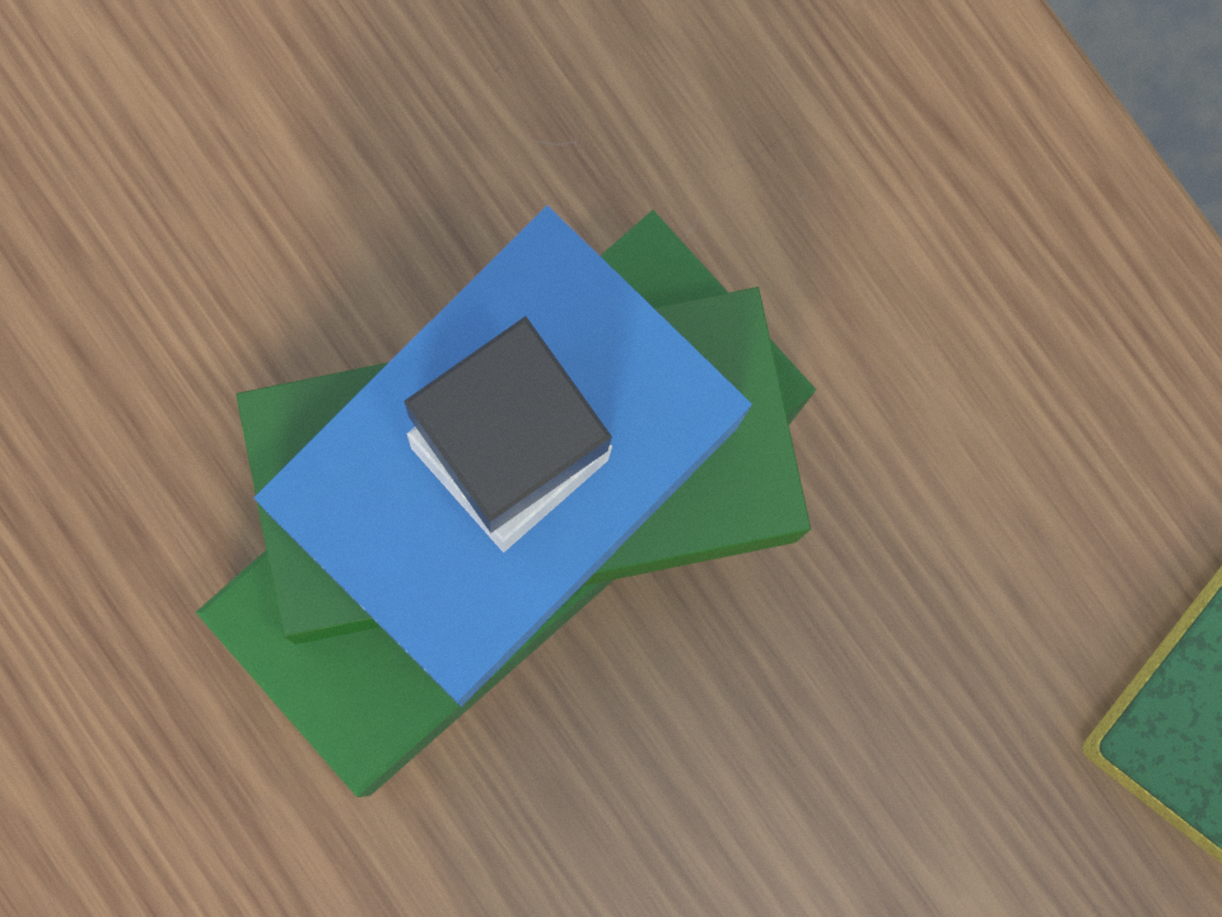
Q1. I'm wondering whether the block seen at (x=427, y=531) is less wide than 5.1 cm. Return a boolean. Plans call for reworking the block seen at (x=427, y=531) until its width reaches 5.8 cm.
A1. False

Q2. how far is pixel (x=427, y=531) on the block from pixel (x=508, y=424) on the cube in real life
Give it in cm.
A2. 6.4 cm

